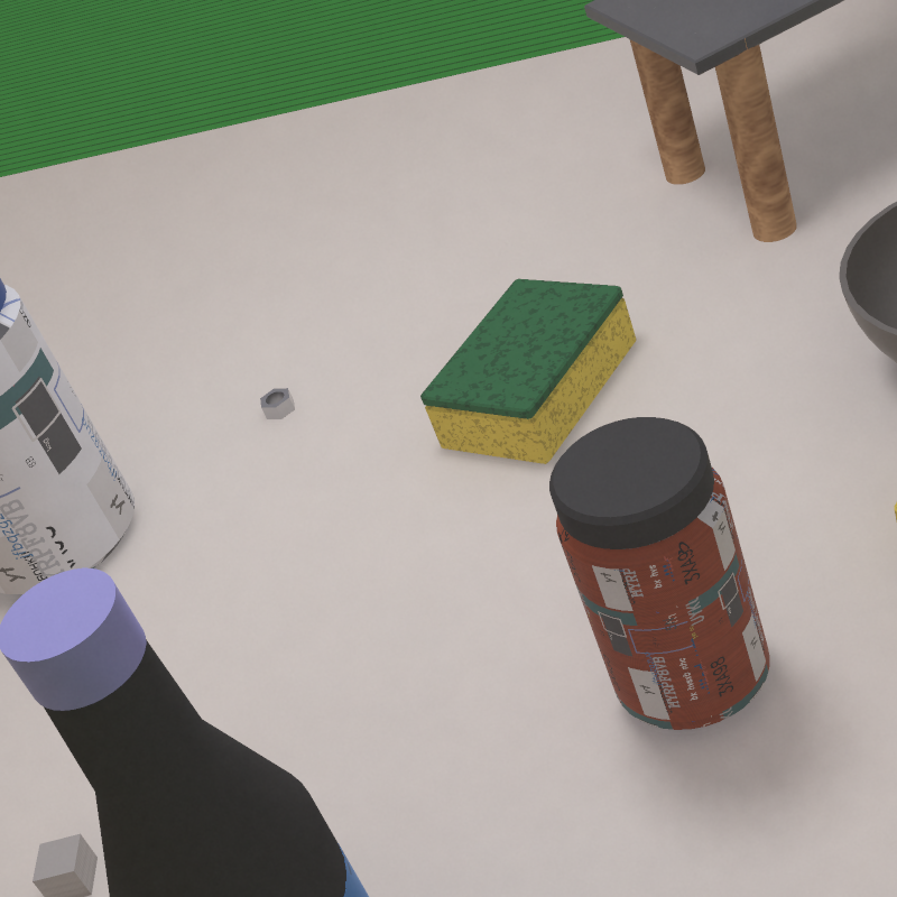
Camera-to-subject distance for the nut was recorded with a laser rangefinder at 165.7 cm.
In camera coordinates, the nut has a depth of 165.7 cm.
